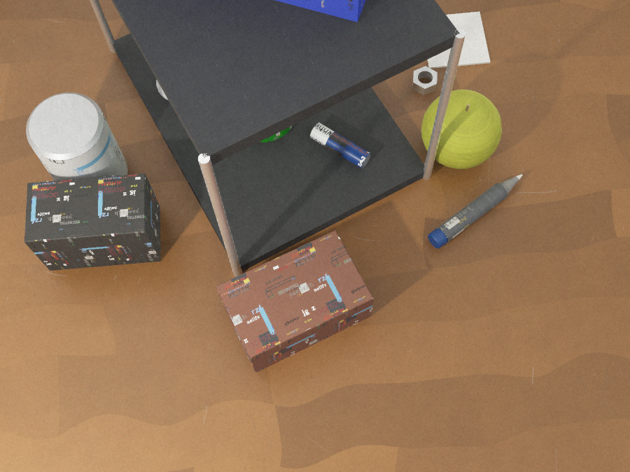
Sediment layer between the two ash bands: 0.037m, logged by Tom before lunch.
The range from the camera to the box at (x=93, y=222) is 0.784m.
